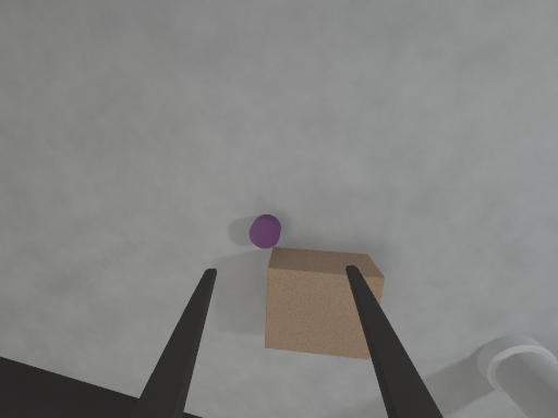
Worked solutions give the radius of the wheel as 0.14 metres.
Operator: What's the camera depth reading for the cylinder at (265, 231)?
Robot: 0.273 metres
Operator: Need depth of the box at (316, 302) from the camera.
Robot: 0.251 metres
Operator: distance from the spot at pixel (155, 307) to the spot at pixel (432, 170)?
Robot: 0.458 metres
